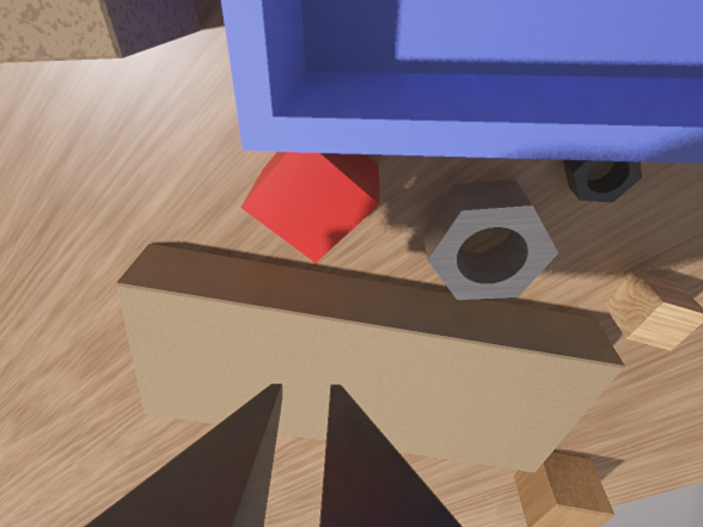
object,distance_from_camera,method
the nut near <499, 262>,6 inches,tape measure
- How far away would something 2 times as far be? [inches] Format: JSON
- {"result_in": 12}
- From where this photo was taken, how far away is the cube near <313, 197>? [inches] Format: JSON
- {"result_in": 5}
